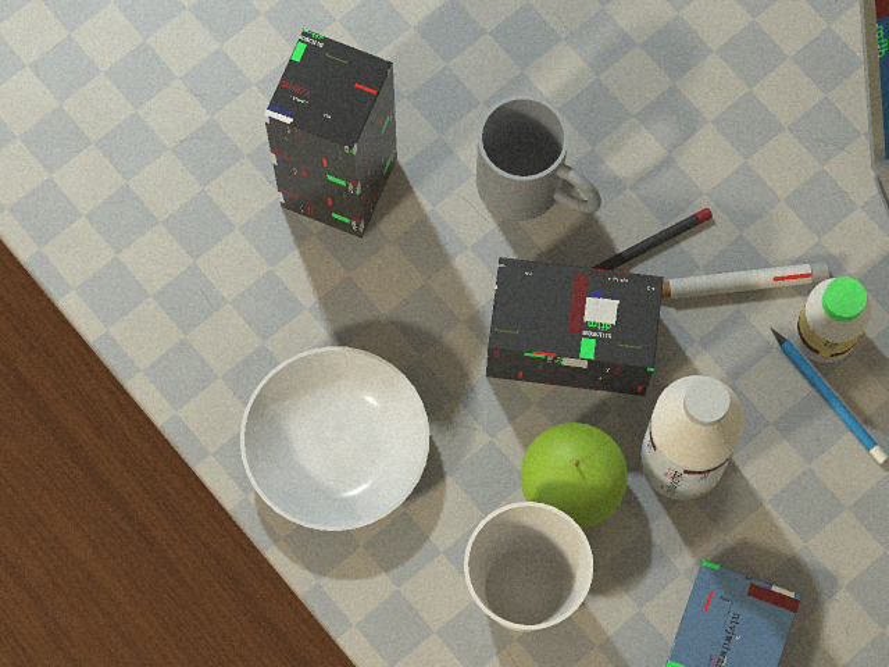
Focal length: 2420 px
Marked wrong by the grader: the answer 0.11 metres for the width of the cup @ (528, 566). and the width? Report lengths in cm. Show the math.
Depth ≈ 168.2 cm
Edges: (471, 594), (585, 536)
Size in pixels = √((585 − 471)² + (594 − 536)²) = 128 px
Real size = depth × size in pixels / focal length = 168.2 × 128 / 2420 = 8.9 cm
